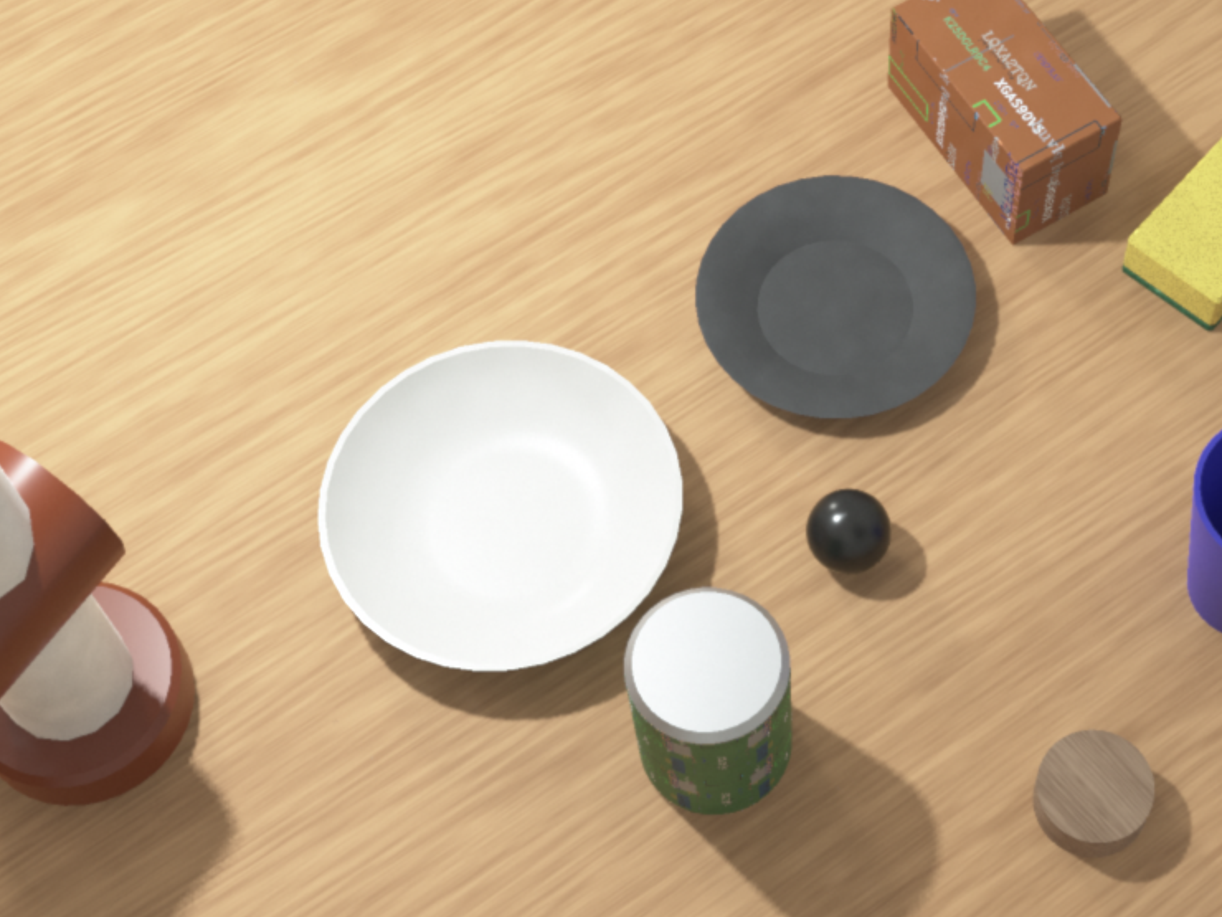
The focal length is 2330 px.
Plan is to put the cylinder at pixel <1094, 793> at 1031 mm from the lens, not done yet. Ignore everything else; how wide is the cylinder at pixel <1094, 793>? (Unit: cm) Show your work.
Depth ≈ 109.1 cm
Edges: (1037, 774), (1148, 812)
Apparent size = √((1148 − 1037)² + (812 − 774)²) = 117 px
True size = depth × apparent size / focal length = 109.1 × 117 / 2330 = 5.5 cm
